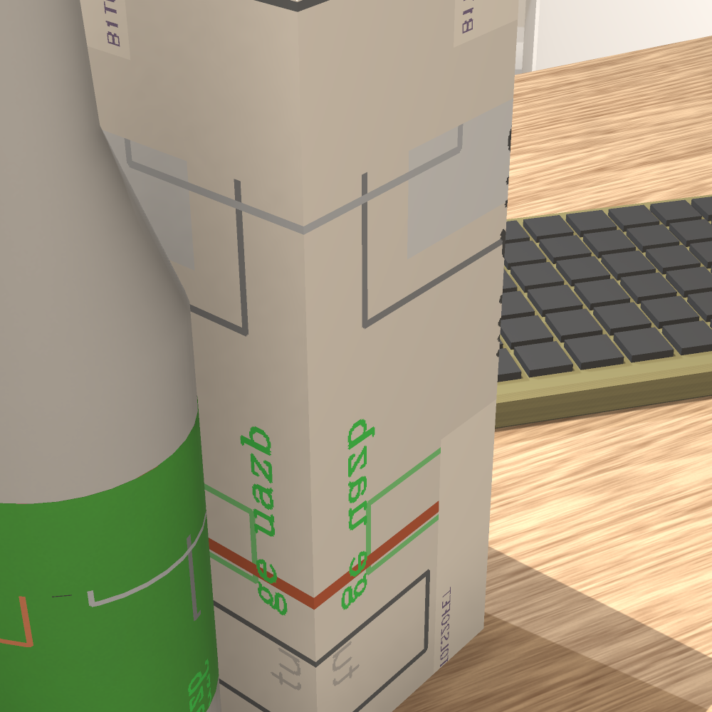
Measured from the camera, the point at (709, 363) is 20 inches away.
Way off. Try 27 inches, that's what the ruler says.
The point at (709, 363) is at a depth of 27 inches.
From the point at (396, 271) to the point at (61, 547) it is 5 inches.
